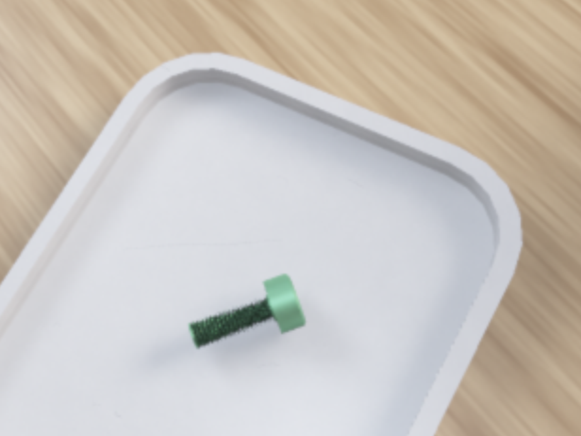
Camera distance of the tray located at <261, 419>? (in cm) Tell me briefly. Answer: Roughly 18.6 cm from the viewpoint.
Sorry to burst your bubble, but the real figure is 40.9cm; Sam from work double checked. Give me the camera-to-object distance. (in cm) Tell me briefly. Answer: It's 40.9 cm away.
